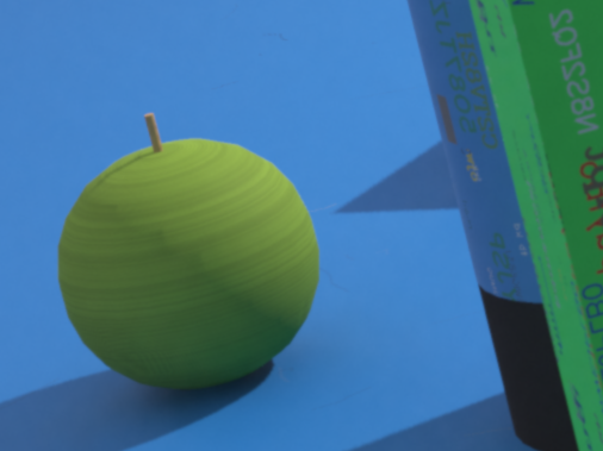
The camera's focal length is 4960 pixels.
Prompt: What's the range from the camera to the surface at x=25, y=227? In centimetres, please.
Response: About 149.2 cm

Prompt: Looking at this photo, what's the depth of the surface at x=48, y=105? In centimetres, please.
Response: About 162.6 cm

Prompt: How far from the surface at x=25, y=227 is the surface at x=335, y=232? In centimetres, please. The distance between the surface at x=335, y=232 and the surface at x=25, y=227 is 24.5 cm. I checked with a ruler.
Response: 24.5 cm

